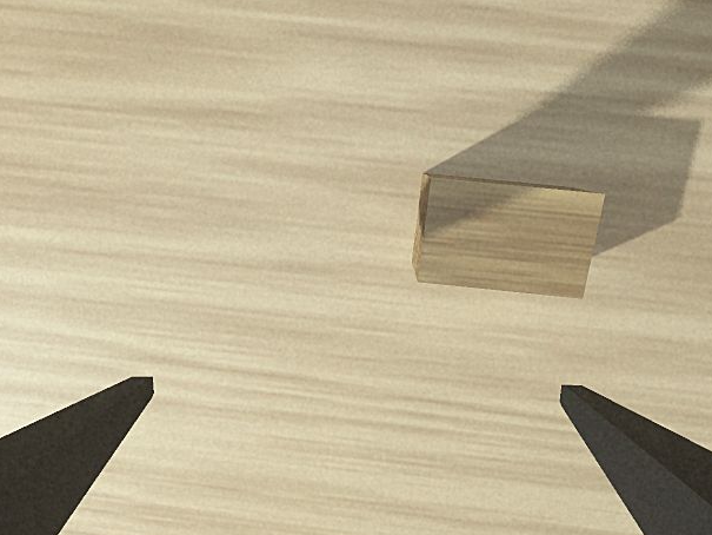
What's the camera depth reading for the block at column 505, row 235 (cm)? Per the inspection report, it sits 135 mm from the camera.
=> 13.5 cm.
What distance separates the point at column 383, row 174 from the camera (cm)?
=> 15.8 cm.
